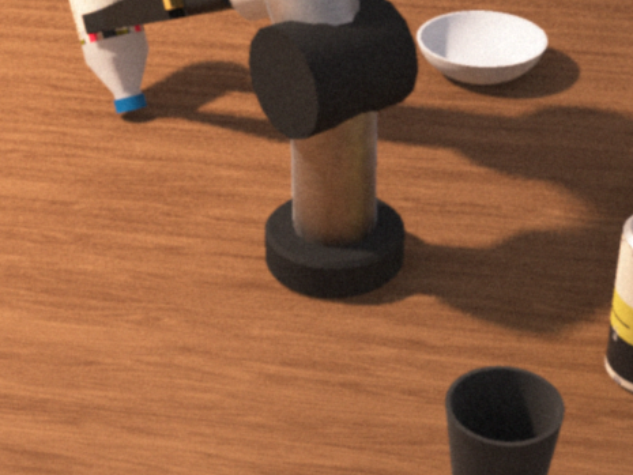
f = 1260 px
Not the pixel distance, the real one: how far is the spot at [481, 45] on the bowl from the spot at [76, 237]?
0.509 metres
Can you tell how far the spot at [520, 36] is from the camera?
1.32 metres
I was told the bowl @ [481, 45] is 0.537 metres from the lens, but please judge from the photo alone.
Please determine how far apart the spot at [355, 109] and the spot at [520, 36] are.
0.47 metres
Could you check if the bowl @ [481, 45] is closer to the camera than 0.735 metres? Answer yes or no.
no
